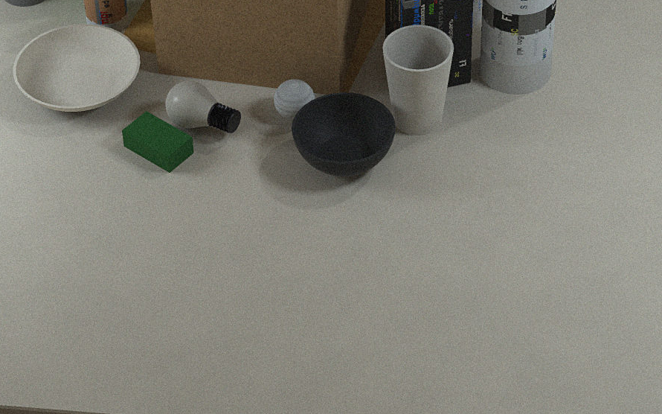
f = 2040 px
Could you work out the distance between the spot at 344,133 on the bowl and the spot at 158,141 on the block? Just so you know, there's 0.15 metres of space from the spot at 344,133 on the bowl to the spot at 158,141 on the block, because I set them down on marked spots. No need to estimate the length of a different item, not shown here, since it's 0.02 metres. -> 0.15 metres
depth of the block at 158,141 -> 1.63 metres
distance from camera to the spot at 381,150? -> 1.59 metres
